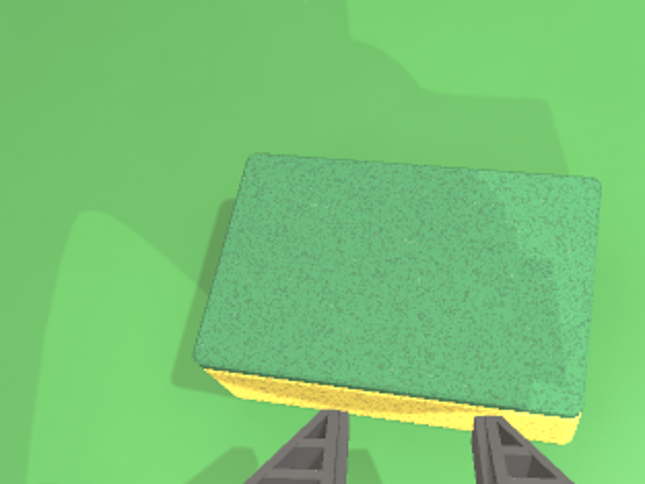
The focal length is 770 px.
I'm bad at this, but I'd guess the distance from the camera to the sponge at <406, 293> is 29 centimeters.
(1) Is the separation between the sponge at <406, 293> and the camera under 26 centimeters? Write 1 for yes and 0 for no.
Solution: 1
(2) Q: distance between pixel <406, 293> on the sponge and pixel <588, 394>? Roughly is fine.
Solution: Approx. 7 centimeters.
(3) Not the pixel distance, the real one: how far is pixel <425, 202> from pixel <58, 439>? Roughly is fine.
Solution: Approx. 15 centimeters.
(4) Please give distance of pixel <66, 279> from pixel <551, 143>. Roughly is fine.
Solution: Approx. 18 centimeters.
